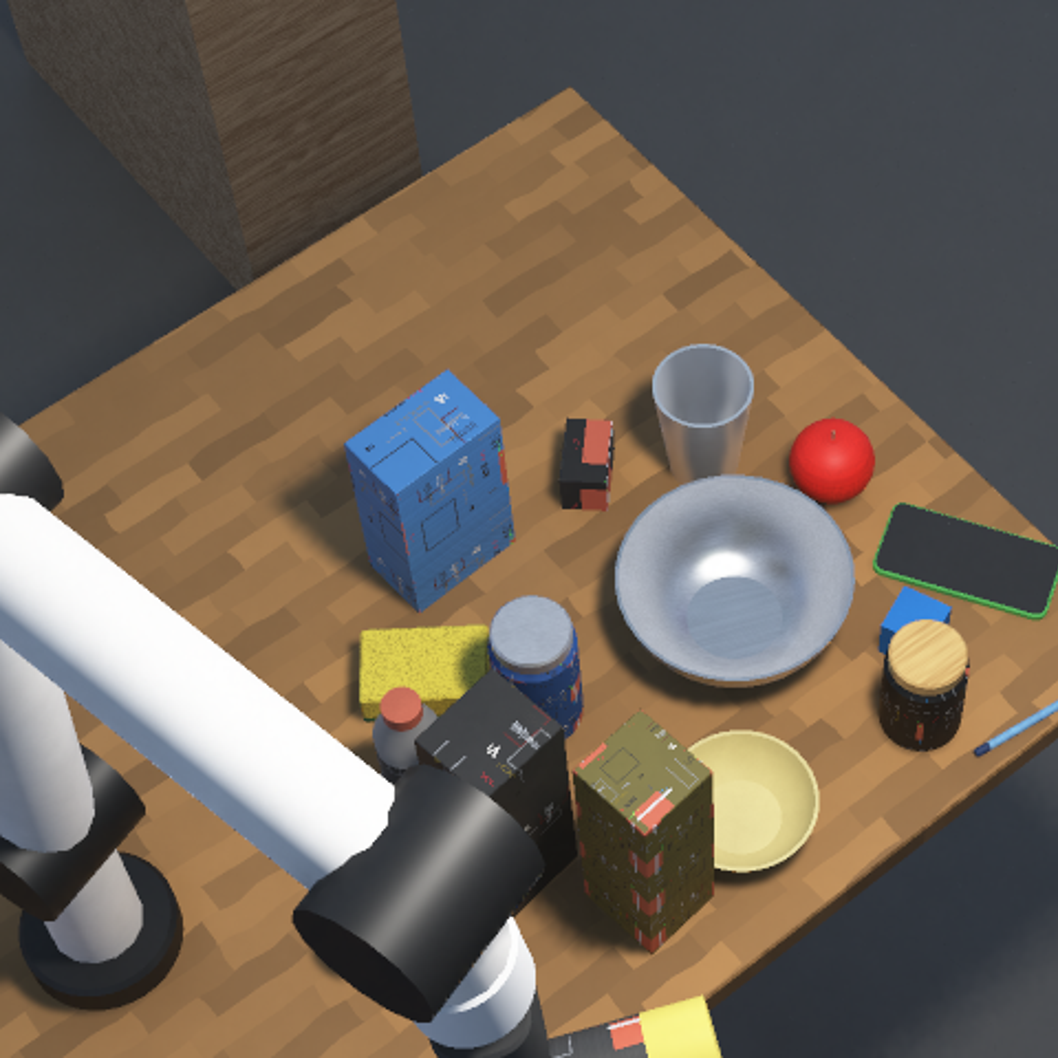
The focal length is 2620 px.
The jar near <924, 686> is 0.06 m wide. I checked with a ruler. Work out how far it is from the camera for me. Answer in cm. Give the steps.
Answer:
Physical span: about 6.0 cm (given)
Edge pixels: (881, 679), (964, 691)
Span in the image = sqrt((964 - 881)^2 + (691 - 679)^2) = 84 px
Depth = focal length * physical span / span in the image = 2620 * 6.0 / 84 = 187.1 cm
